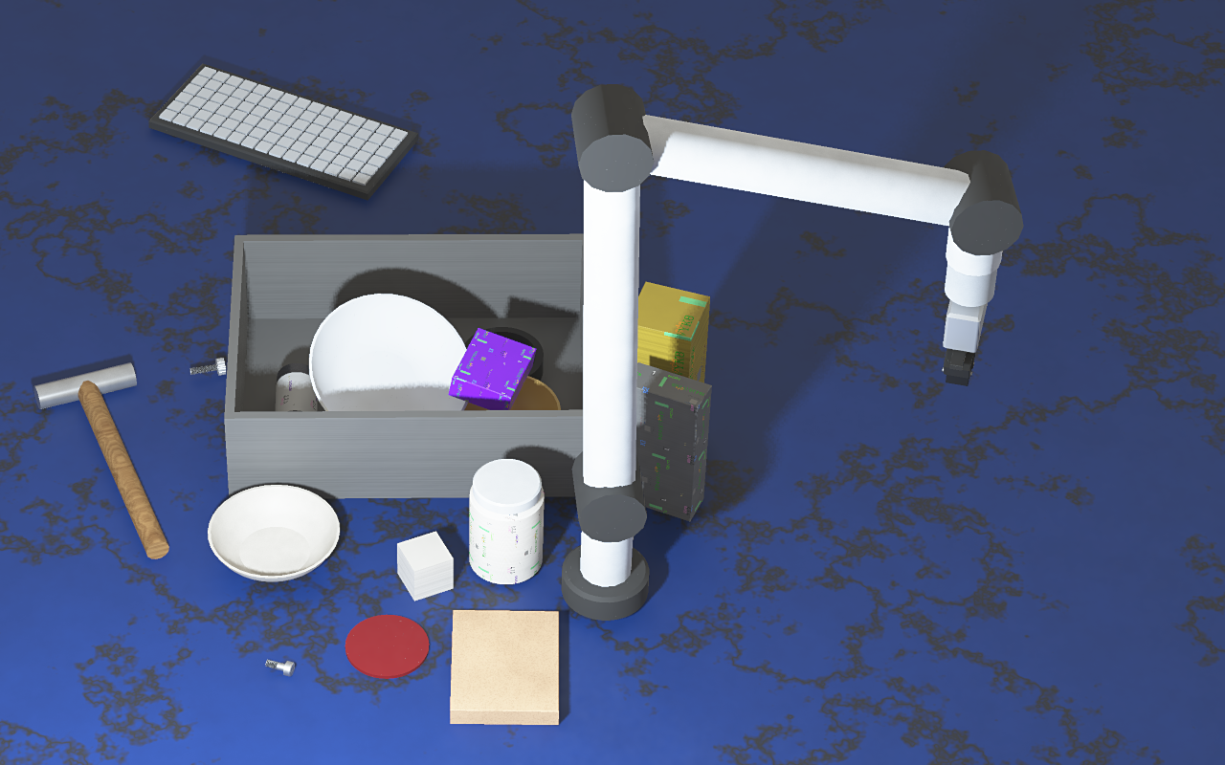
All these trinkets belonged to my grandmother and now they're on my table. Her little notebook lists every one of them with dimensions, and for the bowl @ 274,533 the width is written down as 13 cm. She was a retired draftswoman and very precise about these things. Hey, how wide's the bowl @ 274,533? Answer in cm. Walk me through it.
True size ≈ 13.0 cm (your figure)
So the width is 13.0 cm.
